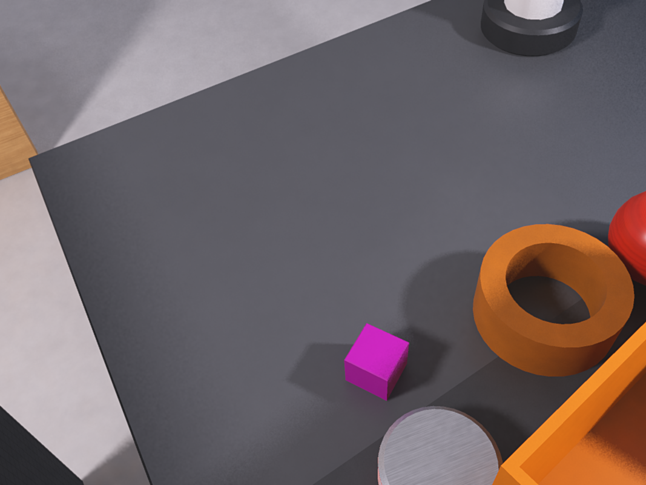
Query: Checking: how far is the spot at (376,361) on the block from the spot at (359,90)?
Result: 35.7cm
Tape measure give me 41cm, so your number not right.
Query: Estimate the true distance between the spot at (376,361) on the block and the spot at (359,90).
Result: 41cm
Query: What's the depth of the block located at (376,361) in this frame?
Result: 57.8cm
